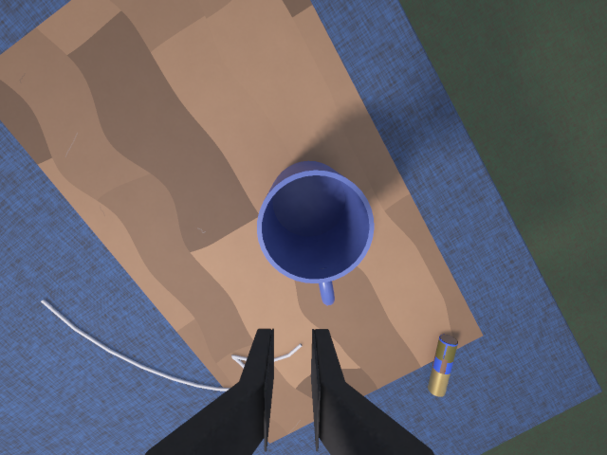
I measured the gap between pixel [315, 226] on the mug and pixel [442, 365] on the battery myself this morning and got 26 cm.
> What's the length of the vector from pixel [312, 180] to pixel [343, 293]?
approx. 15.7 cm
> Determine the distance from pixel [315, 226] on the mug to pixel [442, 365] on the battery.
26 cm
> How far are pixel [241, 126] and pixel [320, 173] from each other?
approx. 15.9 cm
